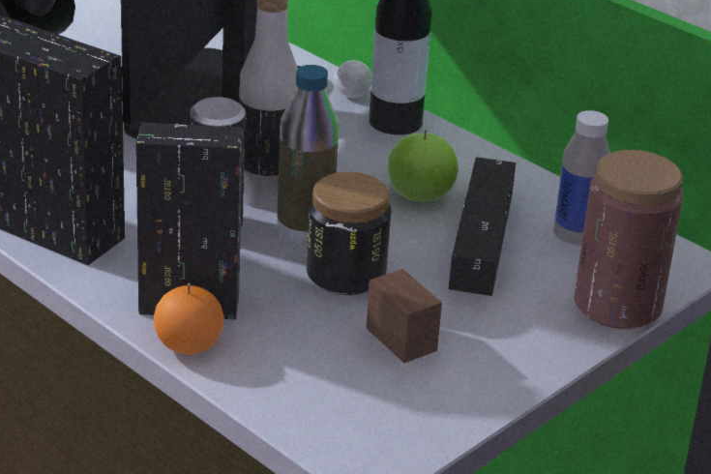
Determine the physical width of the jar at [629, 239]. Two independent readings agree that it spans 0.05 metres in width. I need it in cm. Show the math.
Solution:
Physical size ≈ 5.0 cm (as stated)
So the width is 5.0 cm.
